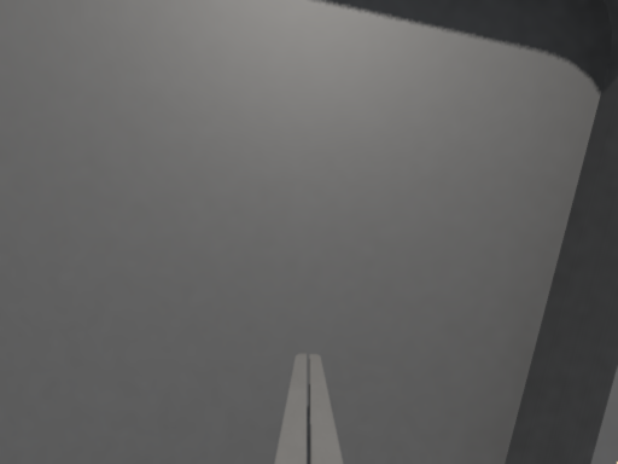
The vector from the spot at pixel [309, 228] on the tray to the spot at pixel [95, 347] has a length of 82 mm.
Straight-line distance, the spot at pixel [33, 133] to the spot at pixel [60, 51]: 28 mm.
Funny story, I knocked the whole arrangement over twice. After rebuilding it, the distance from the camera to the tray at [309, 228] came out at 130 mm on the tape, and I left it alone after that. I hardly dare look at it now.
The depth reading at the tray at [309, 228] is 130 mm.
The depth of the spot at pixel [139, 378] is 133 mm.
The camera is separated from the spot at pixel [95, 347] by 133 mm.
